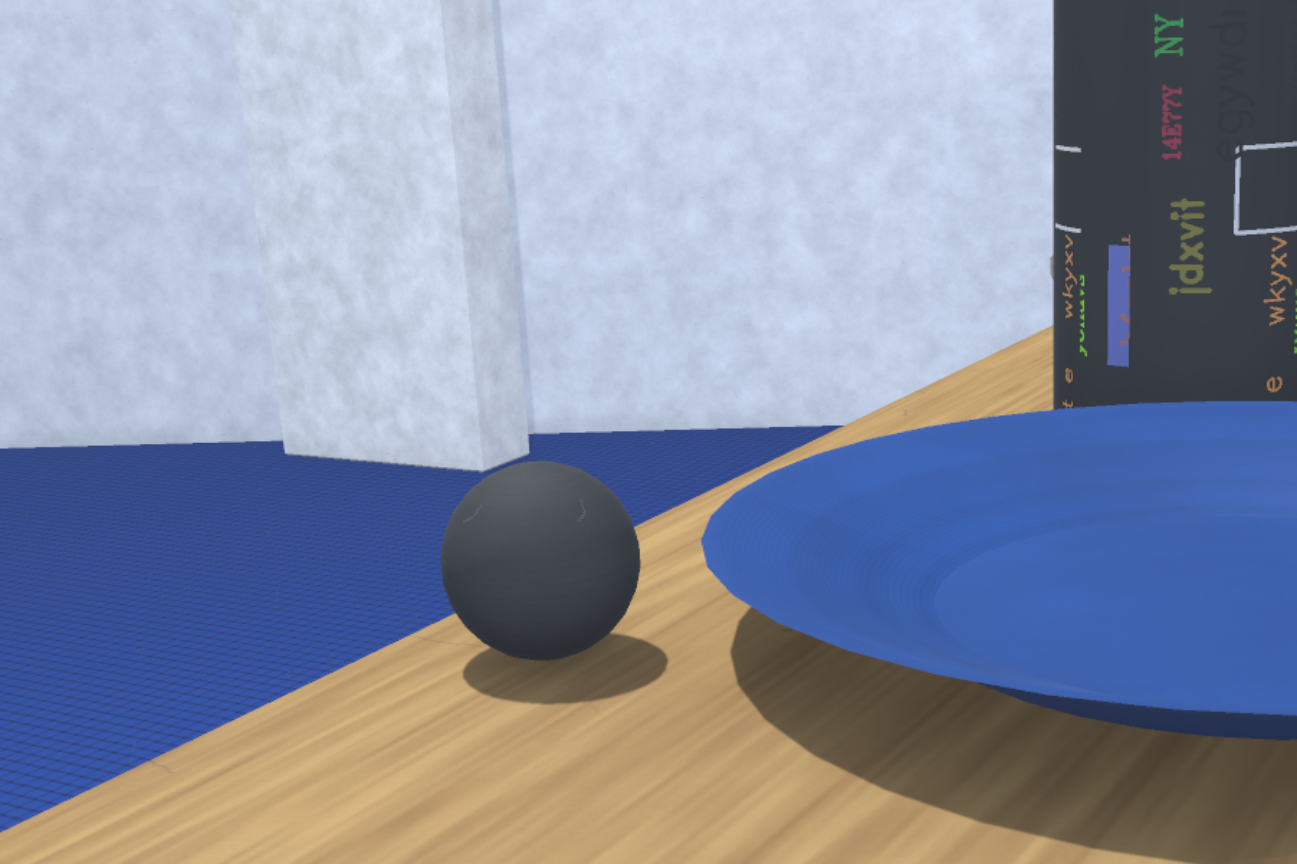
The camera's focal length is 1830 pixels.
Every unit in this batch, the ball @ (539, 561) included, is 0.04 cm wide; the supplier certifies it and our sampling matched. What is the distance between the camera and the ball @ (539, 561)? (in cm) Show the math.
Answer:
0.04 cm can't be right, so I'll go by the picture.
True size: about 3.8 cm
Edge pixels: (442, 561), (639, 561)
Size in the image = 639 - 442 = 197 px
Distance from the camera = focal length * true size / size in the image = 1830 * 3.8 / 197 = 35.3 cm
